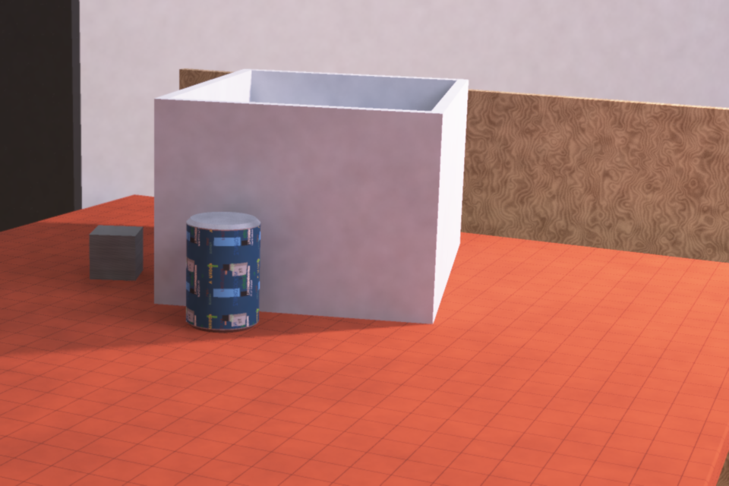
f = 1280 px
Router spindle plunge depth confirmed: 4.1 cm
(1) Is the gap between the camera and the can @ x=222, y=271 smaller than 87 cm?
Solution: no
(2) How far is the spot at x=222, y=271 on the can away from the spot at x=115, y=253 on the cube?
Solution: The distance is about 24.8 cm.
